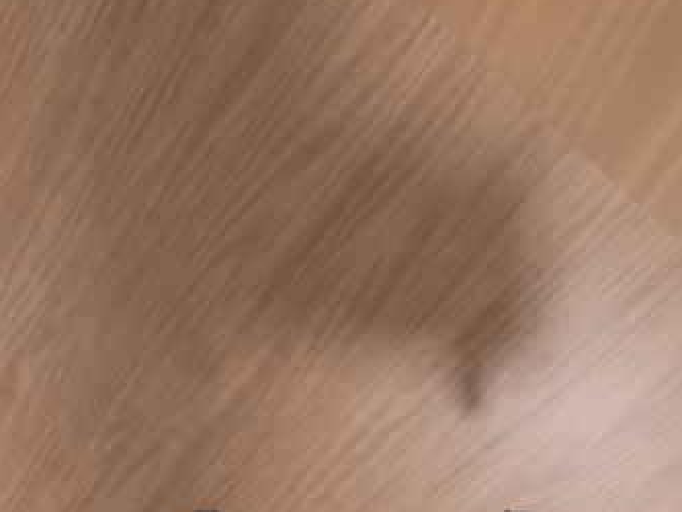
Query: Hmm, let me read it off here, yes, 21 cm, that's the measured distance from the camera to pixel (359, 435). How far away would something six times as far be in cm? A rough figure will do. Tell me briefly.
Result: Going by the figure you gave, it's 126 cm.
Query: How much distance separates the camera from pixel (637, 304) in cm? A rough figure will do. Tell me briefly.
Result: 18 cm from the camera.
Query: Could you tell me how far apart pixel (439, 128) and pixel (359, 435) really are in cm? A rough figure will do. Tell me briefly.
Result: Straight line: 11 cm.
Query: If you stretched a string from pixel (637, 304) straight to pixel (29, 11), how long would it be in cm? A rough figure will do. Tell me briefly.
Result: 21 cm
